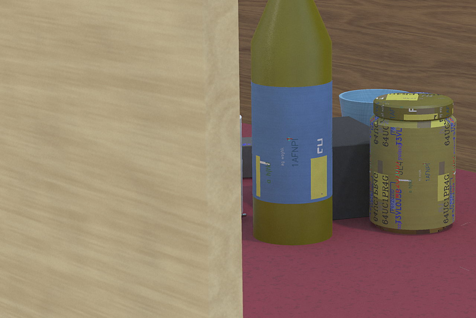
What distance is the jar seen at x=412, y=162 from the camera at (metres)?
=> 1.47 metres
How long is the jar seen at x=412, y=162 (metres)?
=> 0.14 metres
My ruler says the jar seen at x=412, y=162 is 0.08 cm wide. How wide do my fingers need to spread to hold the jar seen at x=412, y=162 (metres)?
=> I think there's been a mix-up: it looks like 0.08 metres, not 0.08 cm.
